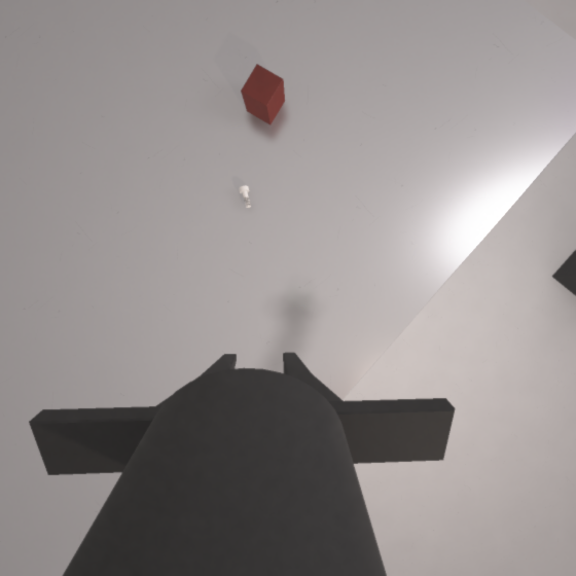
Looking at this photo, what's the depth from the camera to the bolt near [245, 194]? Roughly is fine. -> Approximately 0.41 metres.
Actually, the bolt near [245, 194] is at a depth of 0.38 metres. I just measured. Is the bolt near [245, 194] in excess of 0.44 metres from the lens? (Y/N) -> N
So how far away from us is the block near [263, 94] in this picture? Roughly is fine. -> 0.35 metres from the camera.
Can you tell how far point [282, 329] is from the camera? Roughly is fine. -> Depth: 0.39 metres.
